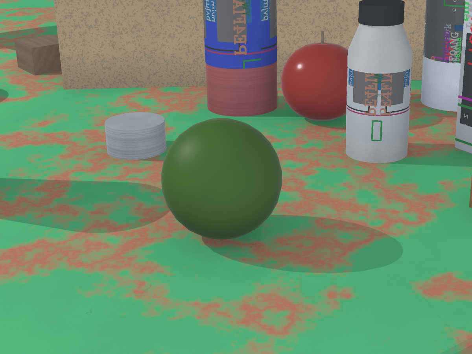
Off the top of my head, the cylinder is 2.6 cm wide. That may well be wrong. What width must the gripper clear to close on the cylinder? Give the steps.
Depth ≈ 58.4 cm
Endpoints: (106, 138), (165, 133)
Apparent size = √((165 − 106)² + (138 − 133)²) = 59 px
Focal length ≈ 810 px
Physical size = depth × apparent size ÷ focal length = 58.4 × 59 ÷ 810 = 4.3 cm
